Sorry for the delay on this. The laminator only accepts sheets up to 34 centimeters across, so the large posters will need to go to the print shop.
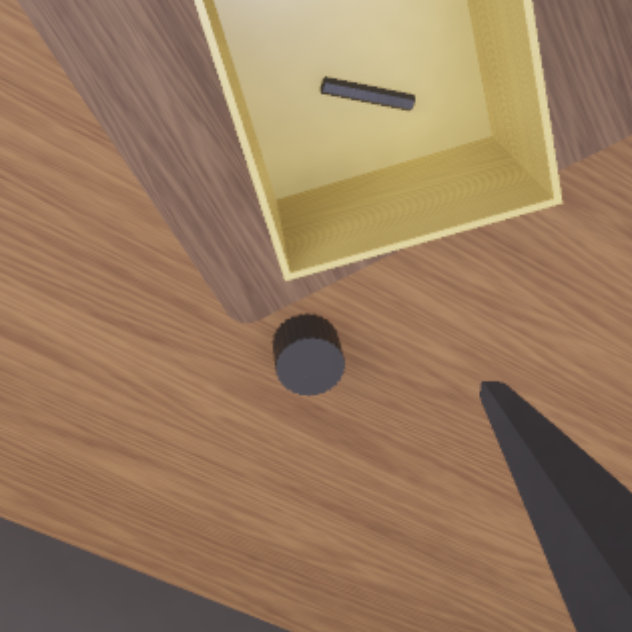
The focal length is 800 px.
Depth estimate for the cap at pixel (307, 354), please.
About 44 centimeters
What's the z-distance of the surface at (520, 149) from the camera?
About 37 centimeters
